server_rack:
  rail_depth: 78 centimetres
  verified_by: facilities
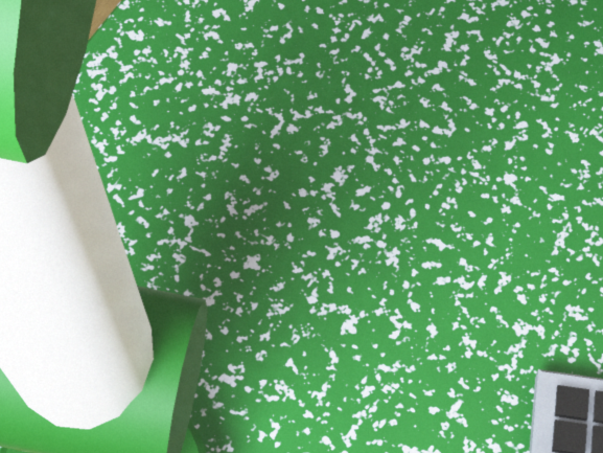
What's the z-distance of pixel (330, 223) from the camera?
102 centimetres.
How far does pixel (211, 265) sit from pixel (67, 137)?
50.3 centimetres.
